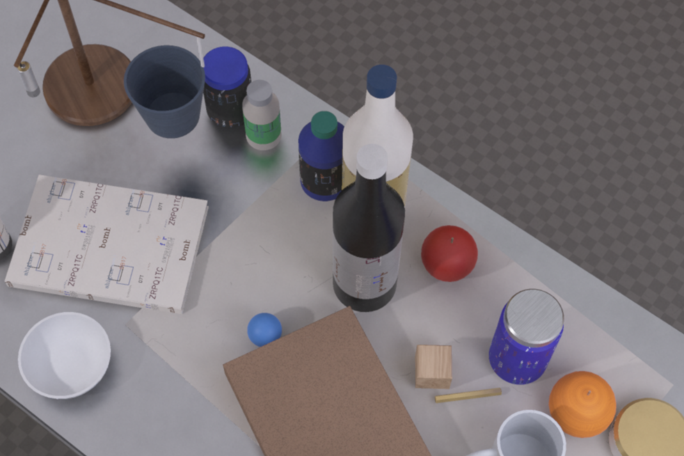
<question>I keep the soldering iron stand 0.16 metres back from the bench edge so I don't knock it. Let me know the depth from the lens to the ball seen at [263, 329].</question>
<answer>Approx. 1.36 metres.</answer>
